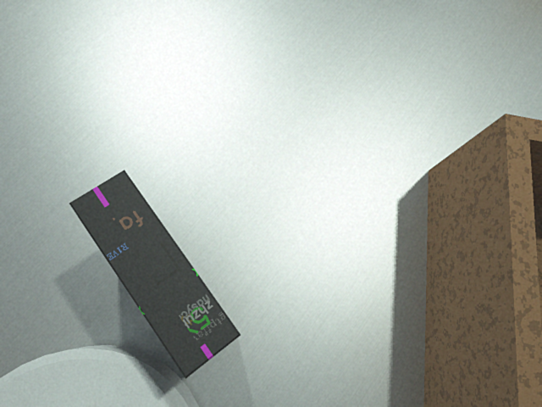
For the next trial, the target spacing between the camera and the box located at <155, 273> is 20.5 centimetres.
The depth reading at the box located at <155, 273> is 15.2 centimetres.
